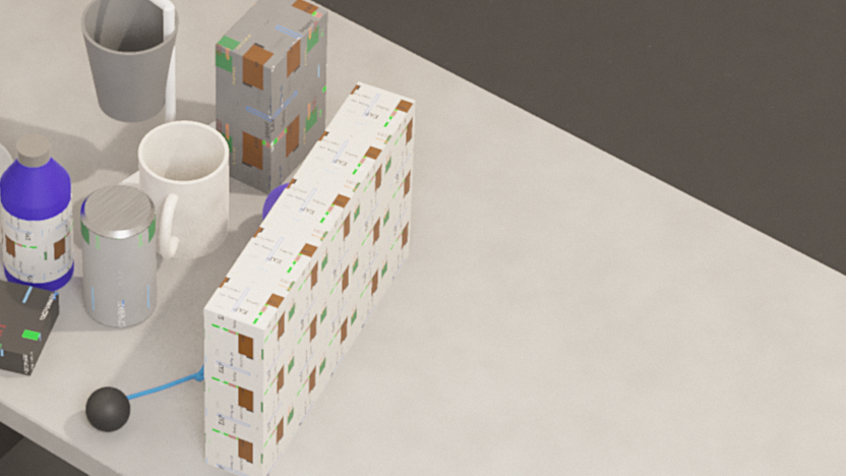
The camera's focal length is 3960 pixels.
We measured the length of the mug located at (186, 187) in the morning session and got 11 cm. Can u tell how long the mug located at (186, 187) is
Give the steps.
Physical size ≈ 11.0 cm (as stated)
There's nothing to calculate: the length is 11.0 cm.
